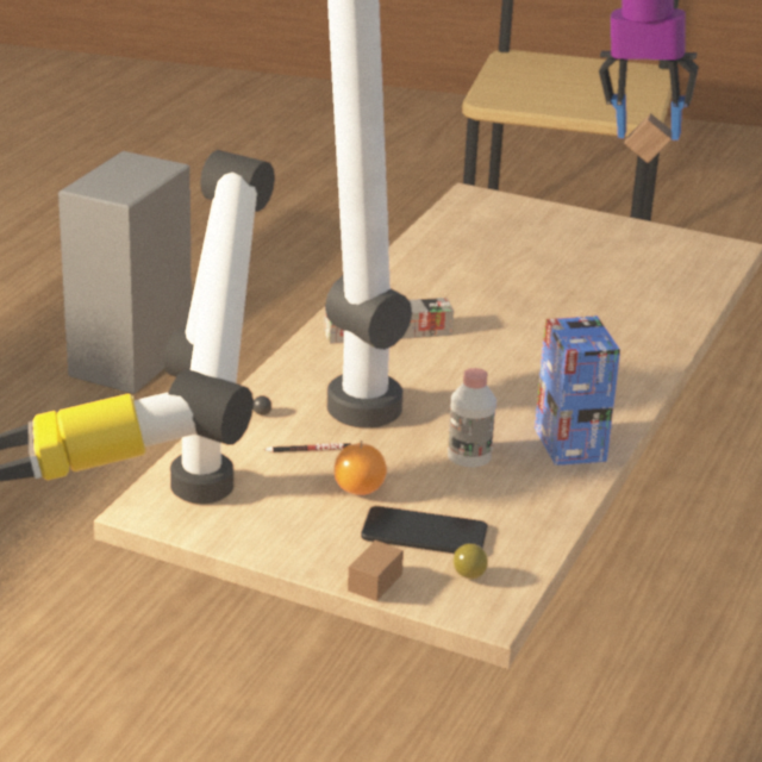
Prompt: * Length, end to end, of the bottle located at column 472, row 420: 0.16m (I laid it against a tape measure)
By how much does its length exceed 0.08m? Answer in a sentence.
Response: It works out to 0.08m.

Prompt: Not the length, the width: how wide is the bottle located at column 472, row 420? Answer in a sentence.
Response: Edge to edge, the bottle located at column 472, row 420 spans 0.07m.

